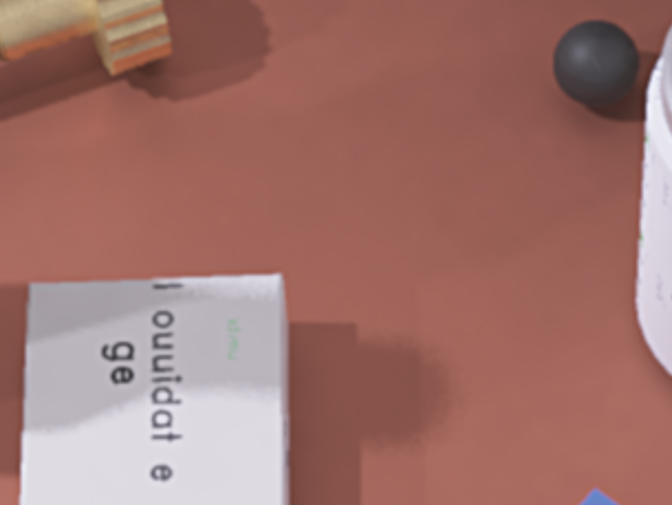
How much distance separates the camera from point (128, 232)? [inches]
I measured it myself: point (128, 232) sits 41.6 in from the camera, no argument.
41.6 in

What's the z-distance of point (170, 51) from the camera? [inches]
42.1 in

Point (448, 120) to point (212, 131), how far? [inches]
2.8 in

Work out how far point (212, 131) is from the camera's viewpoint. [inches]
42.3 in

